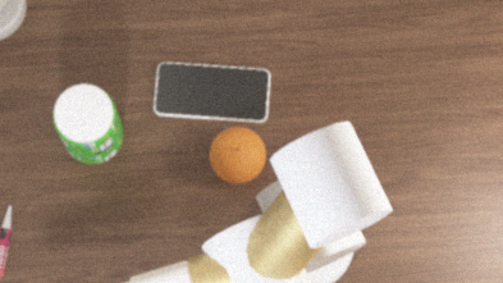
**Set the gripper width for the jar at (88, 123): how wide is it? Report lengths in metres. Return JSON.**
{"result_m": 0.07}

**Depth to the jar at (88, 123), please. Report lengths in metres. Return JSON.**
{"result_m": 1.88}

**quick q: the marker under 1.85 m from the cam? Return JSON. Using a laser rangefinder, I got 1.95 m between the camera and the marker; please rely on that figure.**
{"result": false}

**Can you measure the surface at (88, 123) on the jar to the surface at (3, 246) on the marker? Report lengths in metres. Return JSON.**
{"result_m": 0.21}

